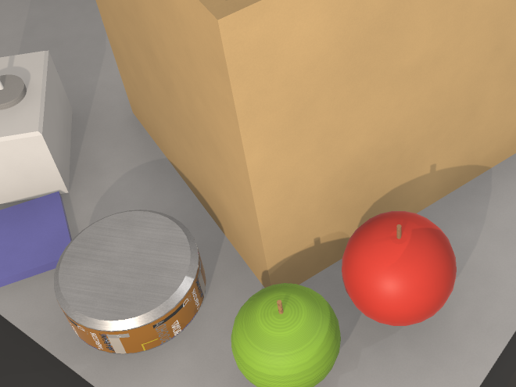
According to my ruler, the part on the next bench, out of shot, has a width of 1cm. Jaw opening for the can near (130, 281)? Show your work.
Distance from the camera ≈ 49.2 cm
Endpoints: (65, 314), (197, 248)
Span in the image = √((197 − 65)² + (314 − 248)²) = 148 px
Focal length ≈ 850 px
True span = distance from the camera × span in the image ÷ focal length = 49.2 × 148 ÷ 850 = 8.6 cm
